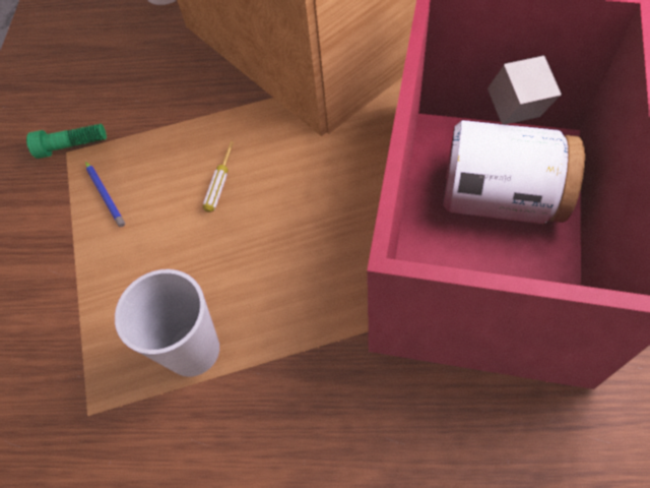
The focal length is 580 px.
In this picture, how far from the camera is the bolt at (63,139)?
26.2 inches
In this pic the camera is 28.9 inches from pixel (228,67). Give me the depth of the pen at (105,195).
25.2 inches
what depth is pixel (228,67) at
28.9 inches
